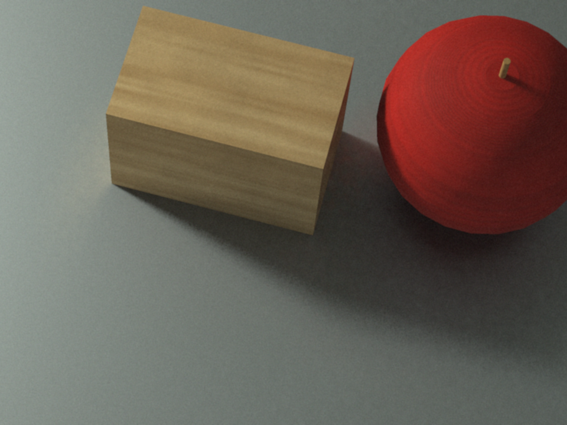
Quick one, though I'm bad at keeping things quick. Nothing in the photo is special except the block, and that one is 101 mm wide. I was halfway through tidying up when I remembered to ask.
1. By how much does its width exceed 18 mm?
83 mm
